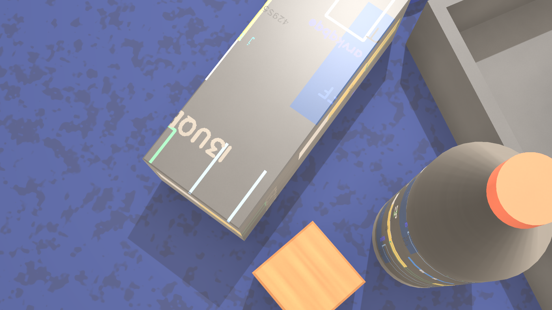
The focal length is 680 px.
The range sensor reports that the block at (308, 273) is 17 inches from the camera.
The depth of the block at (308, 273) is 17 inches.
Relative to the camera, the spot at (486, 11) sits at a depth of 20 inches.
